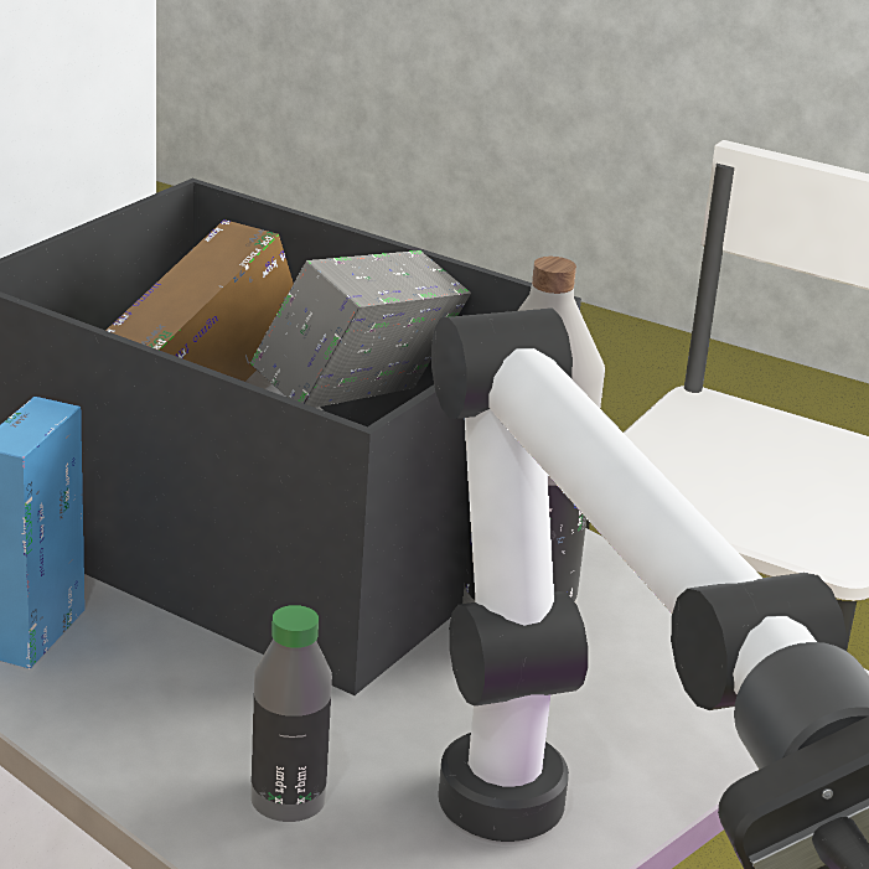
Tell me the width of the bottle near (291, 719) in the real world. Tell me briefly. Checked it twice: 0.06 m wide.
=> The width of the bottle near (291, 719) is 0.06 m.
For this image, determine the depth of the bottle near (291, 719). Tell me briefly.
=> The depth of the bottle near (291, 719) is 1.52 m.
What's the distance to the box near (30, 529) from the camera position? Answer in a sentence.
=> Seen from the camera, the box near (30, 529) lies at a depth of 1.68 m.
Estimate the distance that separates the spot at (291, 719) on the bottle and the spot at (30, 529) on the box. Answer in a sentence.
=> As the crow flies, the spot at (291, 719) on the bottle to the spot at (30, 529) on the box is 0.31 m.
